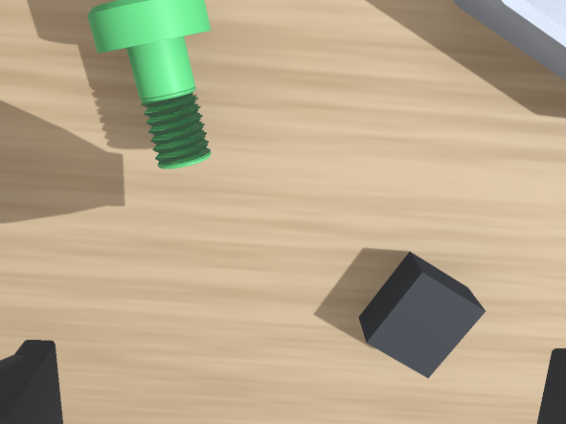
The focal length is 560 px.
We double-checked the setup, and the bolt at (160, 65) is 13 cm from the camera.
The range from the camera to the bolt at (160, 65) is 13 cm.
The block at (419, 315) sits 16 cm from the camera.
